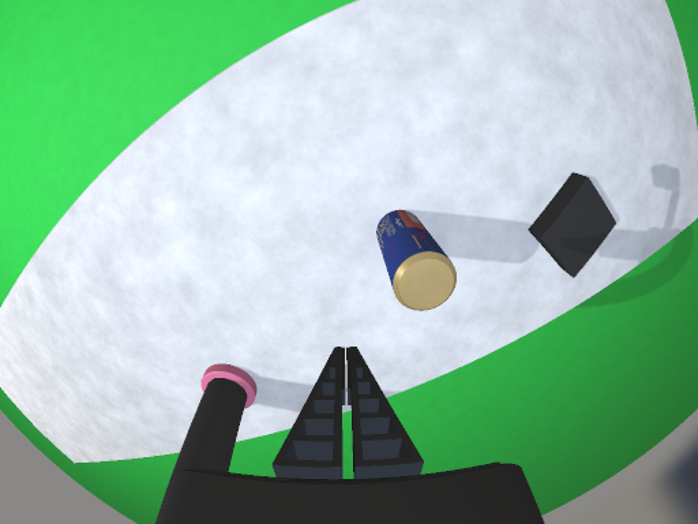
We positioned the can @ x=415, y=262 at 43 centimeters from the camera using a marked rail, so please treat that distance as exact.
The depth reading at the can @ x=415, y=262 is 43 centimeters.
